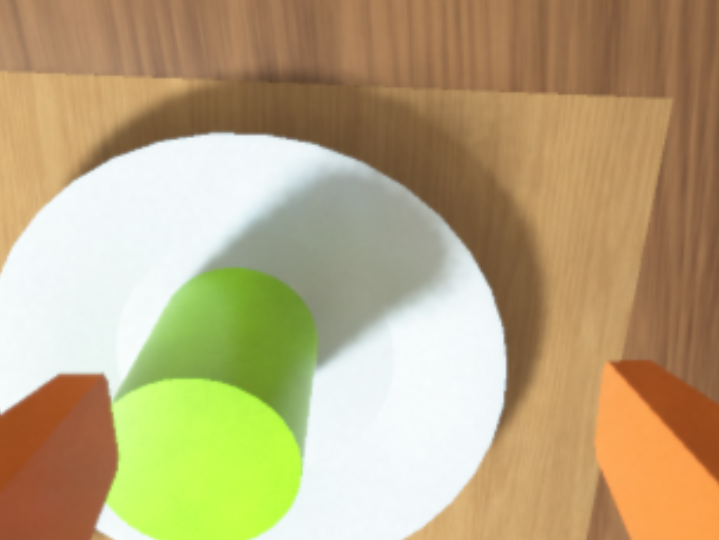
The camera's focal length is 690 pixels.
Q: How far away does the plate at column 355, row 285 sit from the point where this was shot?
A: Around 270 mm.
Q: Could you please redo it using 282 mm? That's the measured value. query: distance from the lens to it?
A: 282 mm.
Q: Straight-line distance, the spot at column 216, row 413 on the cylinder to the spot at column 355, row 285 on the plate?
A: Around 88 mm.
